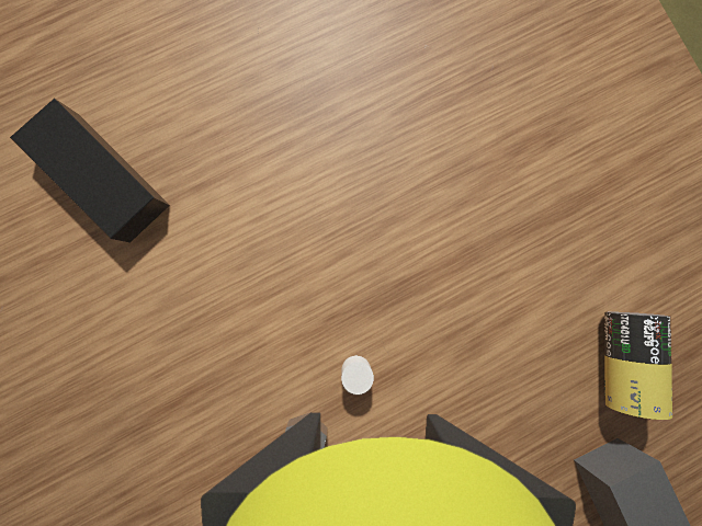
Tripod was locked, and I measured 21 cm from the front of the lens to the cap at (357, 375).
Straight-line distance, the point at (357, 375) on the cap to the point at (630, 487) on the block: 17 cm.
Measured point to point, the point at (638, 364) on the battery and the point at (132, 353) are 31 cm apart.
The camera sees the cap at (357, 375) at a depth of 21 cm.
